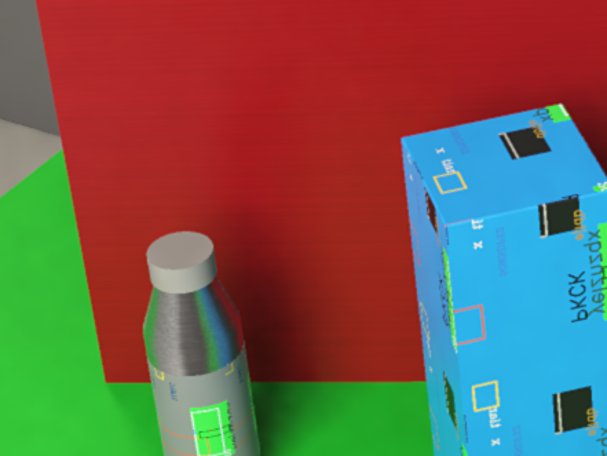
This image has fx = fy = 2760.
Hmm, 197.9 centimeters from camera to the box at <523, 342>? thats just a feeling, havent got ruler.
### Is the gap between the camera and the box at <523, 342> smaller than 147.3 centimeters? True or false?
true

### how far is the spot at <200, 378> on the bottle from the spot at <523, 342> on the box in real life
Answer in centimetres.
~16.9 centimeters

